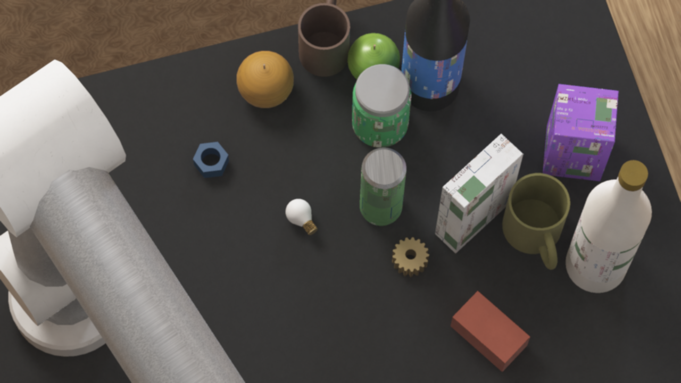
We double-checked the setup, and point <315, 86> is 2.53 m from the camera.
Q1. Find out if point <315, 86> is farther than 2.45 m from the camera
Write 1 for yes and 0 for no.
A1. 1

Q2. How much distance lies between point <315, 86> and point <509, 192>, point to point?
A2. 0.33 m

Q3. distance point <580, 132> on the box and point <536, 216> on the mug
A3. 0.15 m

